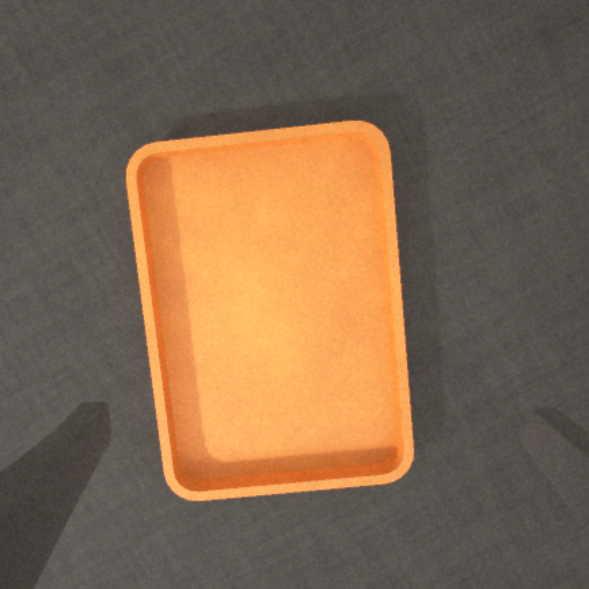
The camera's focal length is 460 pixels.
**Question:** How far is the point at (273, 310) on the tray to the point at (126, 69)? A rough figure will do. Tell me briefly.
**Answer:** It comes to 14 centimetres.

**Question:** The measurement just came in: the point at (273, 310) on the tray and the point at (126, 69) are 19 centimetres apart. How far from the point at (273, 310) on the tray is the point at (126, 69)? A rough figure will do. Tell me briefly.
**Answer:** I get 19 centimetres.

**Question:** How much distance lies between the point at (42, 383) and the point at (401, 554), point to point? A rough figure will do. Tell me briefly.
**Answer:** I get 29 centimetres.

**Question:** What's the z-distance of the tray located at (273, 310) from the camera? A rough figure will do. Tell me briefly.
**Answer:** 32 centimetres from the camera.

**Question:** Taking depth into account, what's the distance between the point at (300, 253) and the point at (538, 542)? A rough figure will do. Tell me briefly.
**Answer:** It comes to 27 centimetres.

